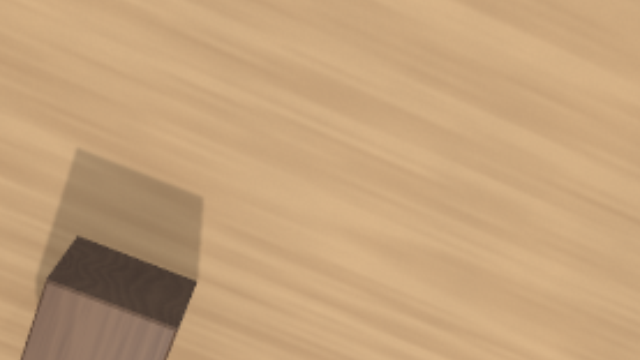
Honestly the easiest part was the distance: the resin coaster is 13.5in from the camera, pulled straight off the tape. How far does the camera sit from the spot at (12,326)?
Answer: 11.3in.
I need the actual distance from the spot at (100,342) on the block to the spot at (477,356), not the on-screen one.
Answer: 4.1in.
